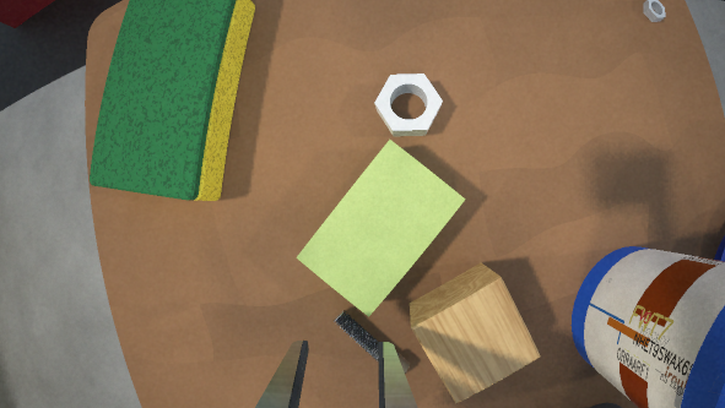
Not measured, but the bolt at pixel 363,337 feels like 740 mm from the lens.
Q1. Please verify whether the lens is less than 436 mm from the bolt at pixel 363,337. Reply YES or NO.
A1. YES

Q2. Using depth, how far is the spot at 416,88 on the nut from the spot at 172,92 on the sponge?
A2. 112 mm

